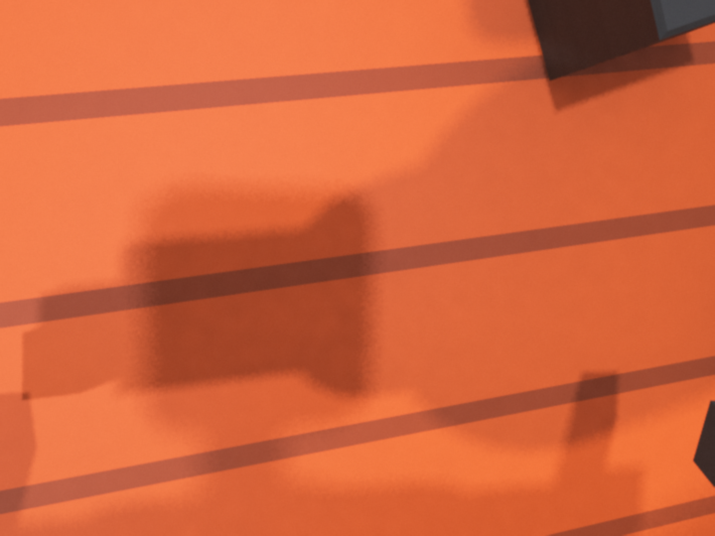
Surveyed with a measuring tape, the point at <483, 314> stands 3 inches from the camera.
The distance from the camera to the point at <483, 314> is 3 inches.
